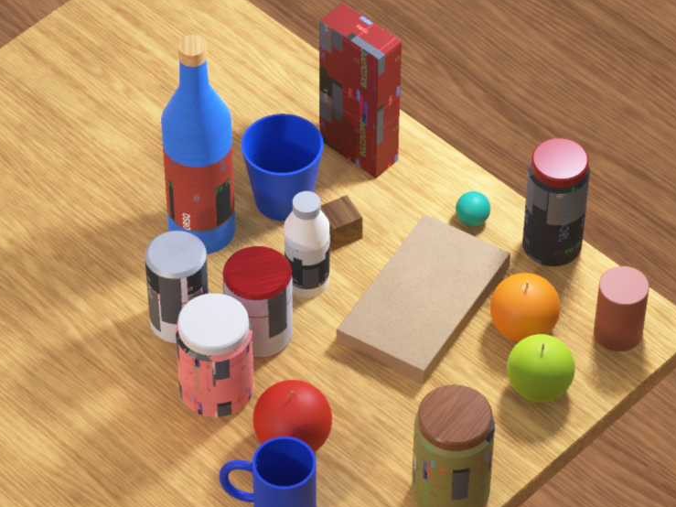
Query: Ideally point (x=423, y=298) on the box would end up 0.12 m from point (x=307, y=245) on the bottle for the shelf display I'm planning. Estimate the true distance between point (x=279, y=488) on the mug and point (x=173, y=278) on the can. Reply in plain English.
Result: approx 0.28 m
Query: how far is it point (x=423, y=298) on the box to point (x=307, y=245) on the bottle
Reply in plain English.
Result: Around 0.14 m, point to point.
